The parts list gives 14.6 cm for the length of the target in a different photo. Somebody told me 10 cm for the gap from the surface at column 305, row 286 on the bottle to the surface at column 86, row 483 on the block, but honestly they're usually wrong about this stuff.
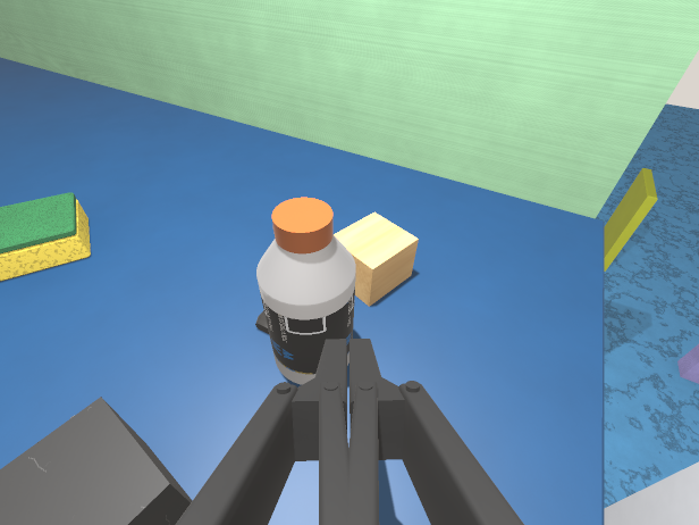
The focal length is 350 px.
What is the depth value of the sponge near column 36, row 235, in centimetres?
29.3
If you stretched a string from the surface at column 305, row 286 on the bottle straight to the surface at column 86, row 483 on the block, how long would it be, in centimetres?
11.8
